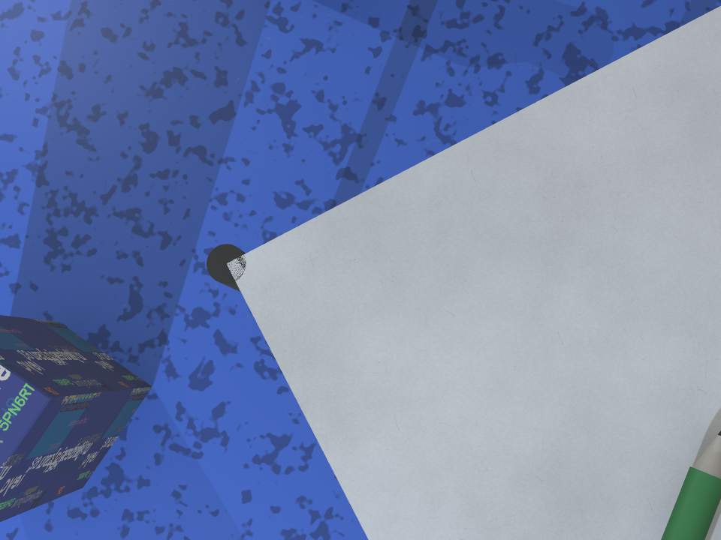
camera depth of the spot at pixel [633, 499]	35.4 centimeters.
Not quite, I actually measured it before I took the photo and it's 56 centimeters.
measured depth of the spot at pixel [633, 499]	56 centimeters.
